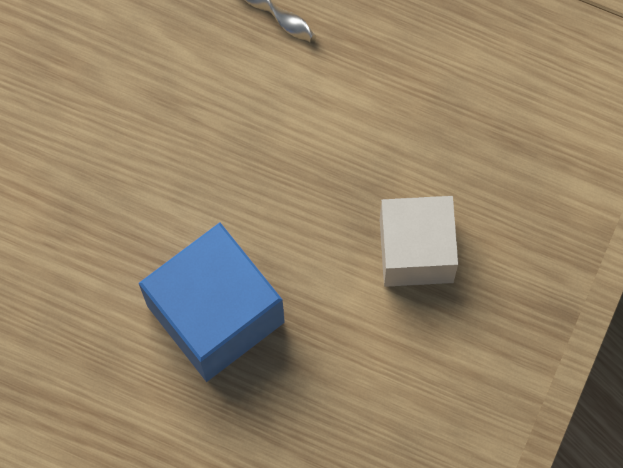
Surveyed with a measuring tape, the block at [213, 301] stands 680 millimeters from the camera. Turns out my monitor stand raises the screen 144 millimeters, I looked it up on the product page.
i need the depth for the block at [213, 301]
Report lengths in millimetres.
The block at [213, 301] sits 680 millimeters from the camera.
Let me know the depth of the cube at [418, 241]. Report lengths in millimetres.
The depth of the cube at [418, 241] is 697 millimeters.
